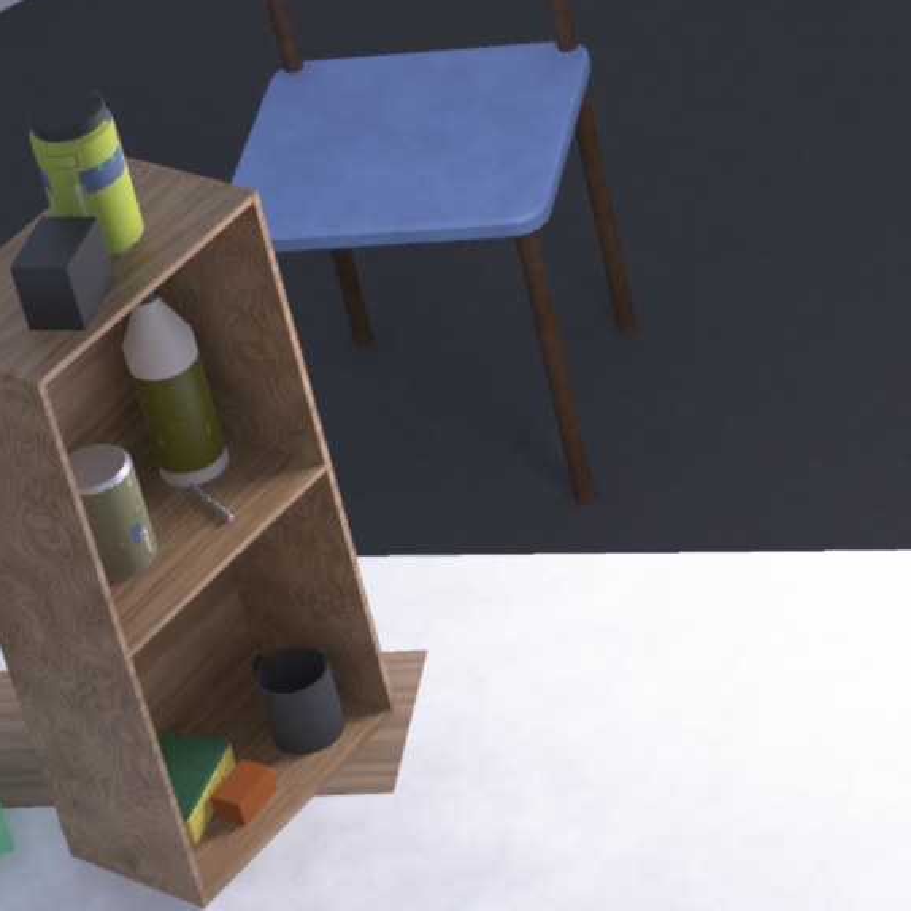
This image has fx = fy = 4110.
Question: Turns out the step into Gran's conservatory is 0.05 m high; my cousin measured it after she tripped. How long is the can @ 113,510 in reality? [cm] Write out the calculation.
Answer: Distance ≈ 380.6 cm
Endpoints: (95, 445), (135, 574)
Apparent size = √((135 − 95)² + (574 − 445)²) = 135 px
Real size = distance × apparent size / focal length = 380.6 × 135 / 4110 = 12.5 cm
